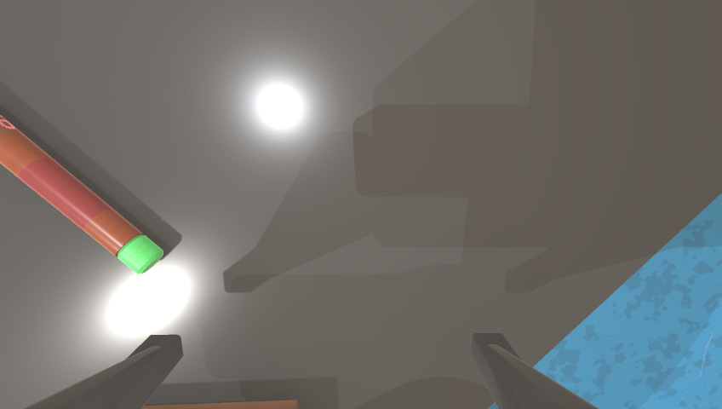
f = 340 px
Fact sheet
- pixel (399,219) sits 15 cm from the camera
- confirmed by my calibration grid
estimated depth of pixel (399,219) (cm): 15
